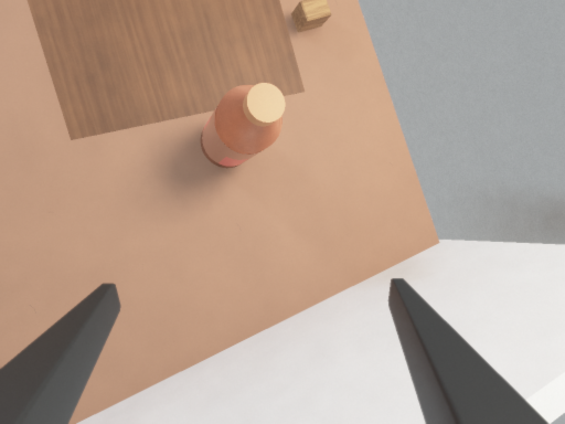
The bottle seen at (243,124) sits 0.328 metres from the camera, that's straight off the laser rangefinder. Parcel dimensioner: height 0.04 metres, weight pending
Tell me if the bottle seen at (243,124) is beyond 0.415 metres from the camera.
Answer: no
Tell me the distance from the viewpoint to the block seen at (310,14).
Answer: about 0.458 metres
